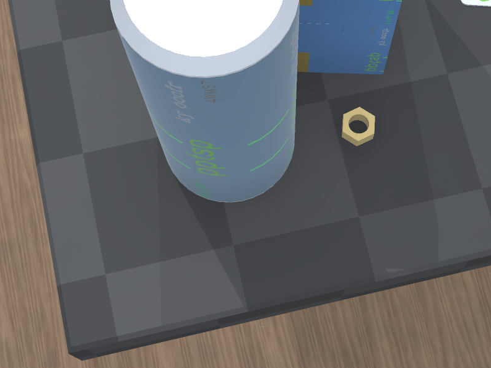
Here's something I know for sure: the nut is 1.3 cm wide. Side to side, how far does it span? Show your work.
True size ≈ 1.3 cm (given)
So the width is 1.3 cm.
